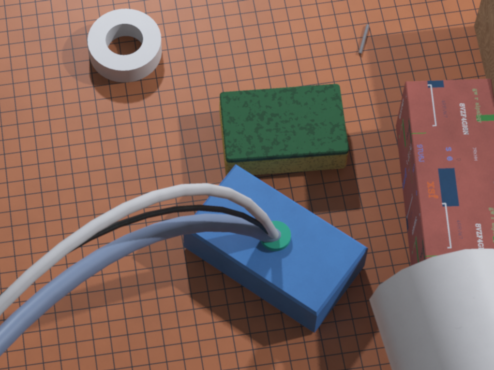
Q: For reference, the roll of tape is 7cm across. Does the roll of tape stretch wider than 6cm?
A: Yes.
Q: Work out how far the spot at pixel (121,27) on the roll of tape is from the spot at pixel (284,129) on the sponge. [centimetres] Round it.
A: Around 20cm.
